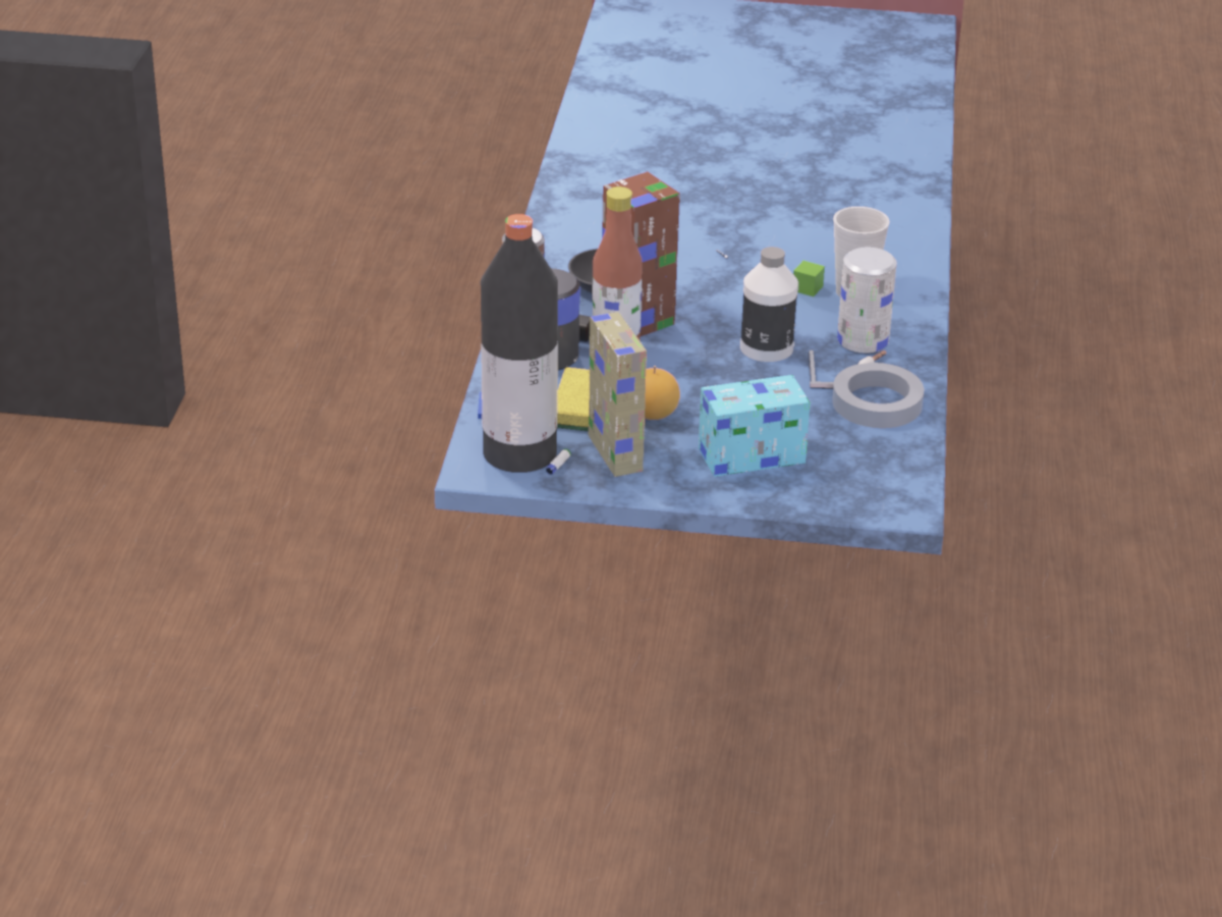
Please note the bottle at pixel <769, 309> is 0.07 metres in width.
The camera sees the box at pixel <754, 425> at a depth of 2.97 metres.
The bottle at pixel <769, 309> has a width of 0.07 metres.
